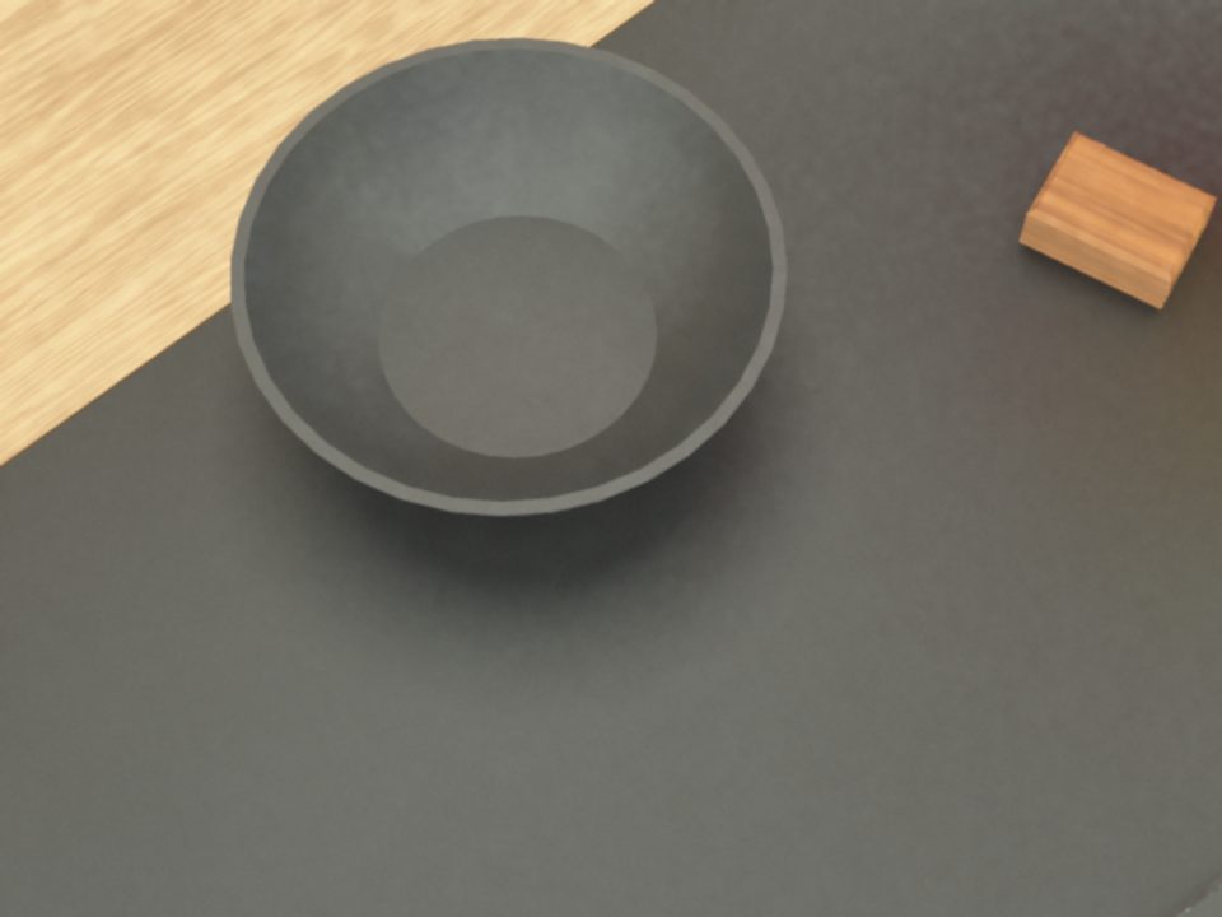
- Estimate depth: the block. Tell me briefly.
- 20.6 inches or so.
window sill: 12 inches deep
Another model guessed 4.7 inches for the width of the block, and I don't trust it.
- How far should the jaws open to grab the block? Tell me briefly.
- 1.4 inches, roughly.
